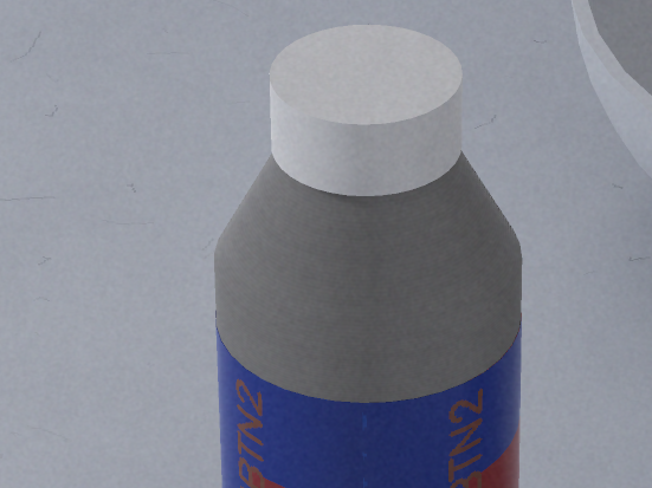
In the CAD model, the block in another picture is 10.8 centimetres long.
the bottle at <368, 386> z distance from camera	60.4 centimetres.
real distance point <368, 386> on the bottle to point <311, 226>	2.7 centimetres.
